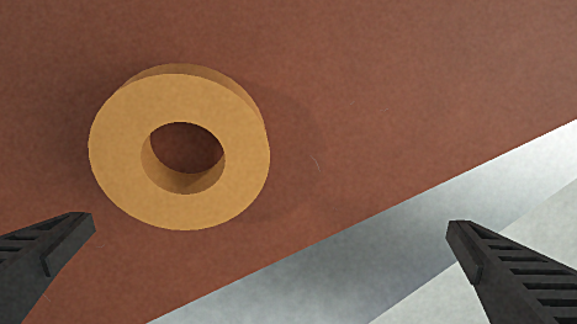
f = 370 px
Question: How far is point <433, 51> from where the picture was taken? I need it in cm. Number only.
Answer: 16.5

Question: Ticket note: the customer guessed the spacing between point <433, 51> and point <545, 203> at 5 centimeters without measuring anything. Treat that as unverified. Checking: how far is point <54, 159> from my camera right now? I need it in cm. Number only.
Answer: 16.4

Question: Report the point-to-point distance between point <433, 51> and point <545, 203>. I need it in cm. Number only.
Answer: 145.6

